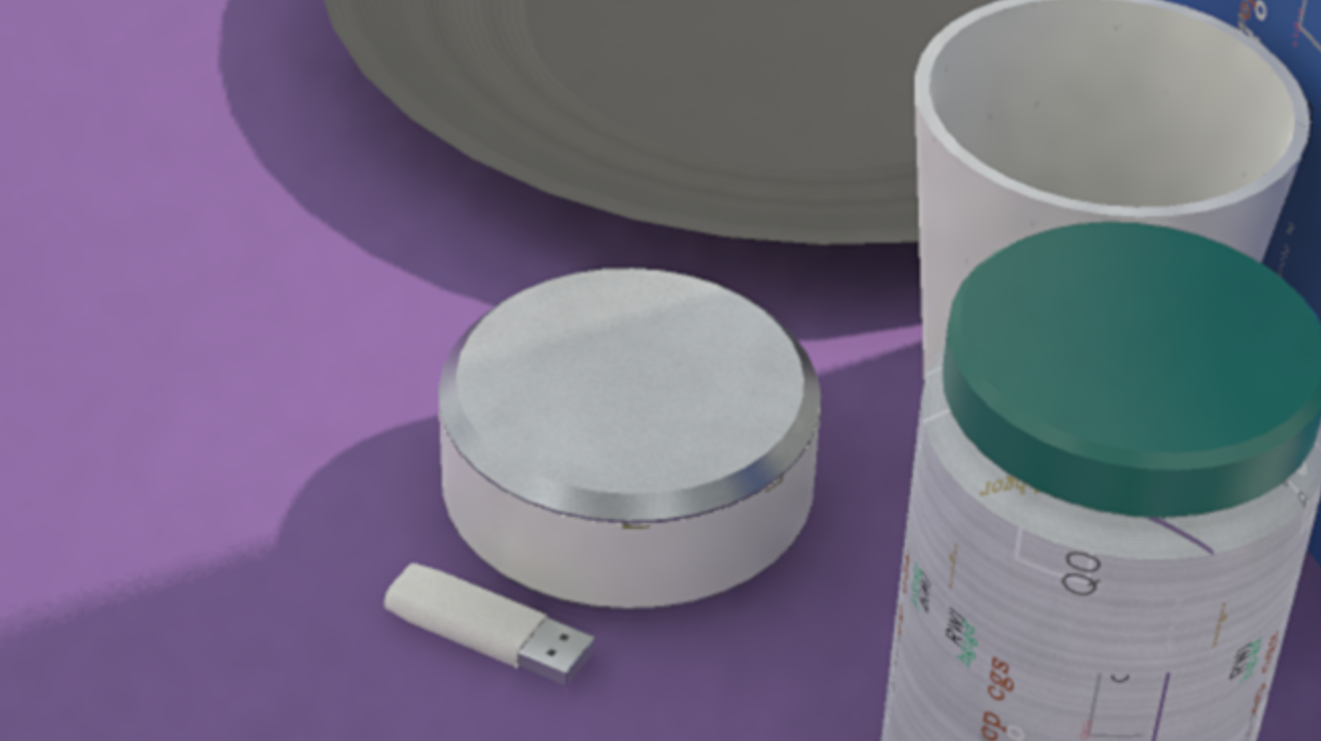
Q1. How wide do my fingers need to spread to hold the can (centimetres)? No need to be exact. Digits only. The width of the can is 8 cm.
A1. 8

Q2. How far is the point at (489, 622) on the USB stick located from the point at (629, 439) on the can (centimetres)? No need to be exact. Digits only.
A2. 5

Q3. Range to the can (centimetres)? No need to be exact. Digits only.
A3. 57

